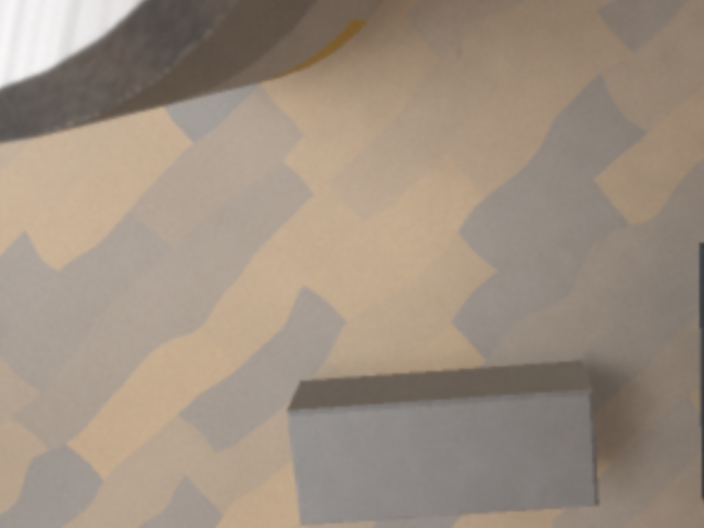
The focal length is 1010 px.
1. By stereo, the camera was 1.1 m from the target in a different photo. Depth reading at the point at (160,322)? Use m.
0.21 m.
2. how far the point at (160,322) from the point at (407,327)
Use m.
0.051 m.
